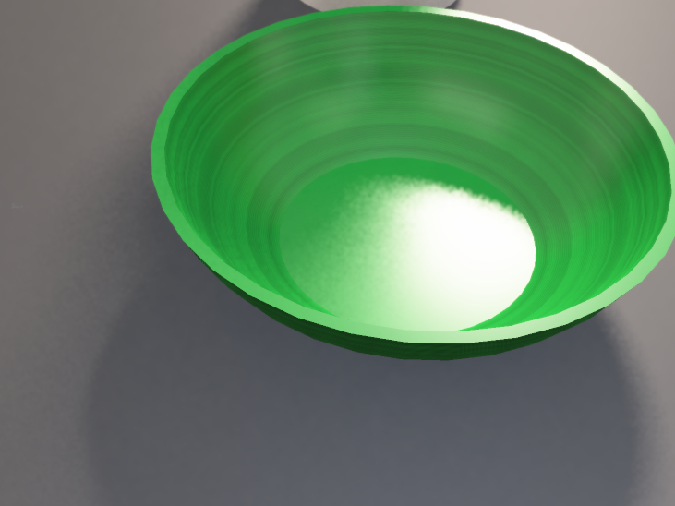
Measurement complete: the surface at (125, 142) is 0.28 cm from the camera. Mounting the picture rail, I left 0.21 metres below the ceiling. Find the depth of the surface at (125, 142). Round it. About 0.28 metres, going by the photo. Is 0.28 cm a typo?
